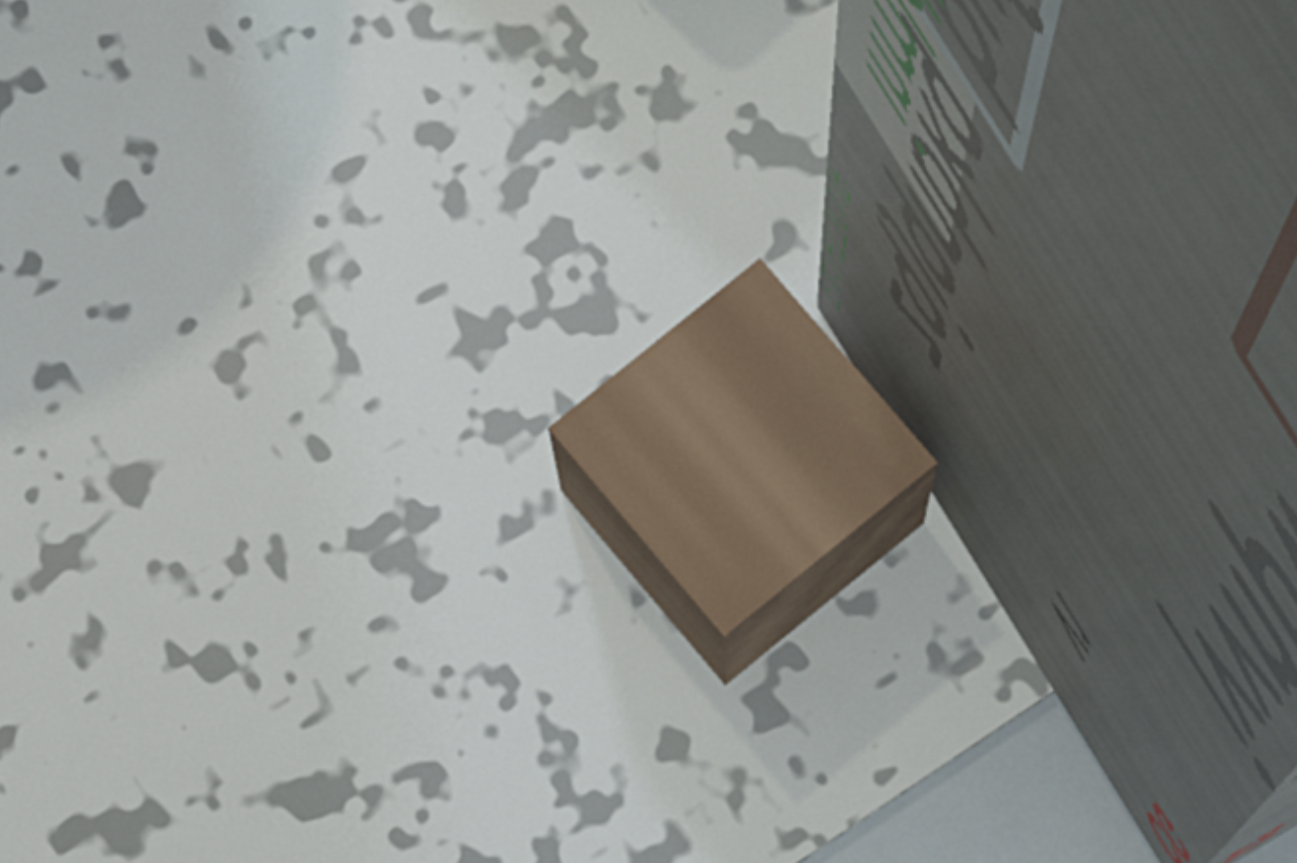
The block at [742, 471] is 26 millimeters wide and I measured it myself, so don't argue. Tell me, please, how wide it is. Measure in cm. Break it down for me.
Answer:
Real size ~ 2.6 cm (your figure)
So the width is 2.6 cm.
